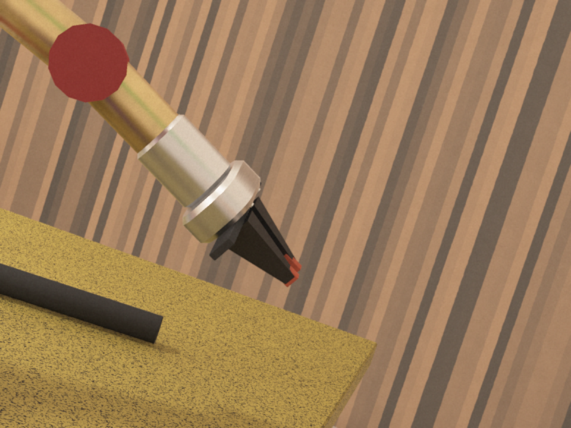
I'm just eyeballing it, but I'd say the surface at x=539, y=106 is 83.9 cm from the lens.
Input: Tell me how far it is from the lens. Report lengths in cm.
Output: 321.2 cm
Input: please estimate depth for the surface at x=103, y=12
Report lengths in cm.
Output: 373.7 cm
